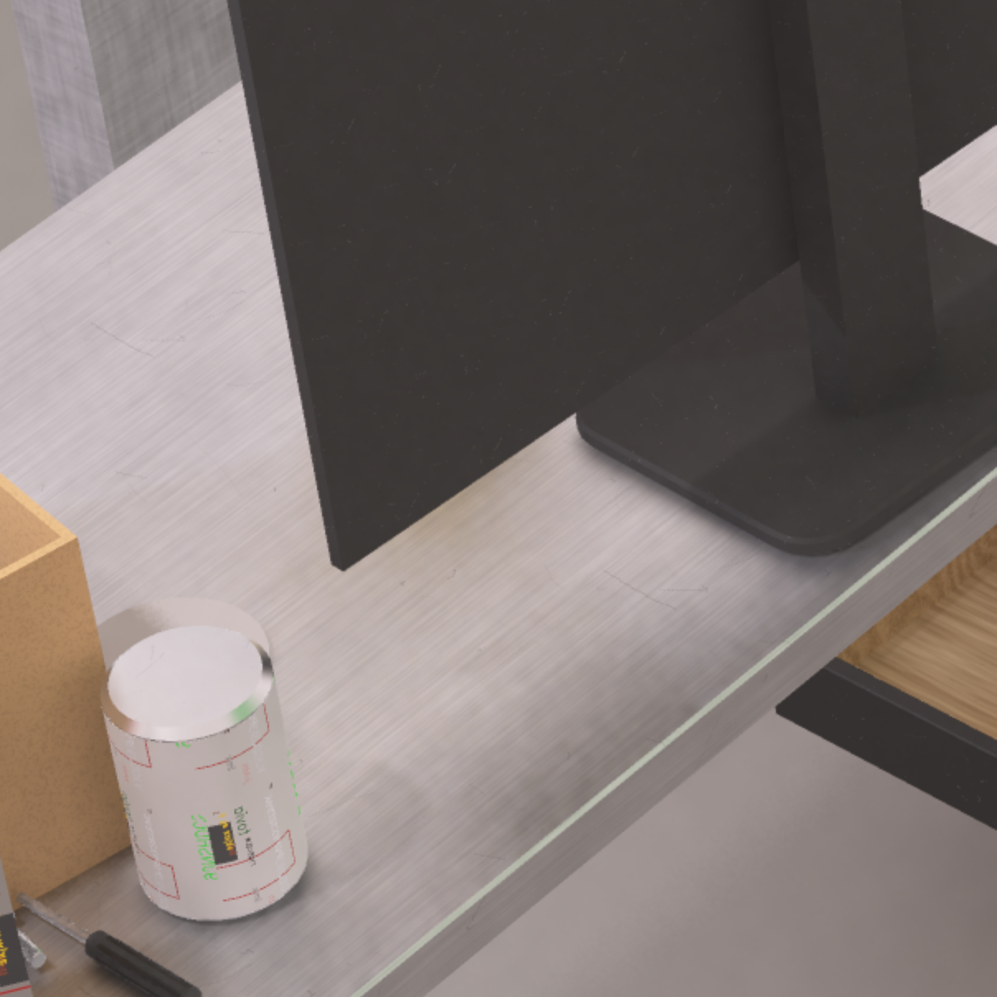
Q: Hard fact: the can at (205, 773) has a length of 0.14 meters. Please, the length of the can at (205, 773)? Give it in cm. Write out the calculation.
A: True size = 14.0 cm (your figure)
So the length is 14.0 cm.
